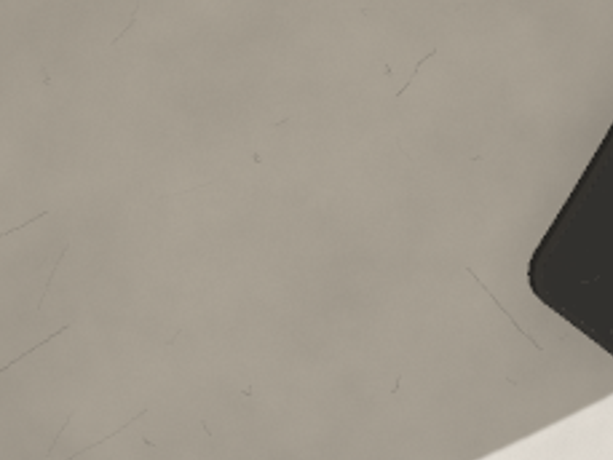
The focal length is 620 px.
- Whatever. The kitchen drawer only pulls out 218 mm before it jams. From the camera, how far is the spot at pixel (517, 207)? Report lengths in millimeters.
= 173
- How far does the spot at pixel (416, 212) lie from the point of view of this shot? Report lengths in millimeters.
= 173
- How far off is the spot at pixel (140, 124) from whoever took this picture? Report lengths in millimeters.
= 168
